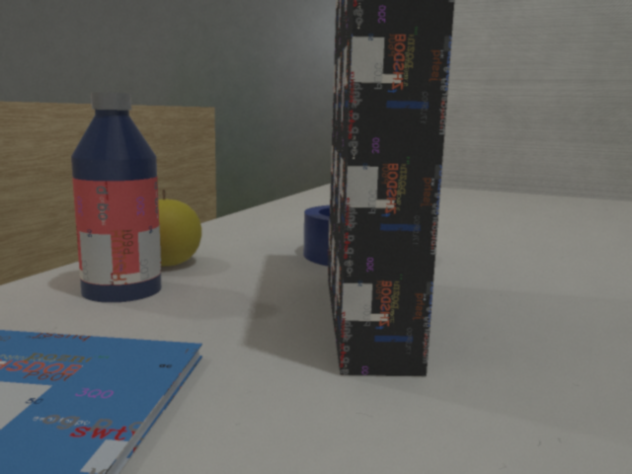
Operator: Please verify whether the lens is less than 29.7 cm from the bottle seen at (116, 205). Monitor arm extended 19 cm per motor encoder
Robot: No
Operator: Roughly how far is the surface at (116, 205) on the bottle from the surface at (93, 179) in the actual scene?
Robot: It comes to 2.6 cm.
